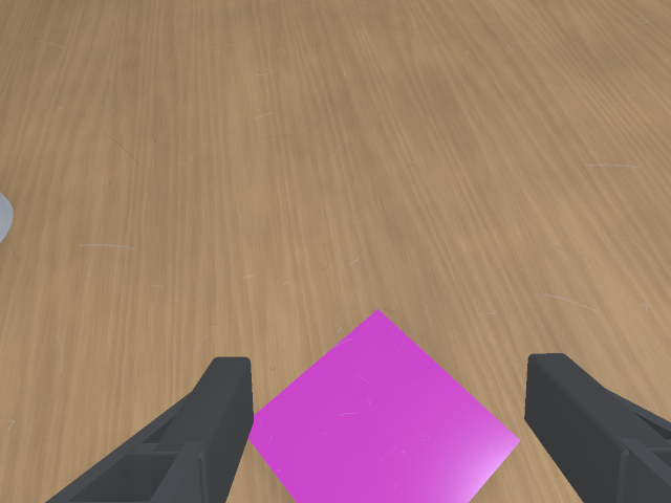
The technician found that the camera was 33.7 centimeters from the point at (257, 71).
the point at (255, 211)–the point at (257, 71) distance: 13.1 centimeters
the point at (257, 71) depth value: 33.7 centimeters
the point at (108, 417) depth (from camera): 20 centimeters
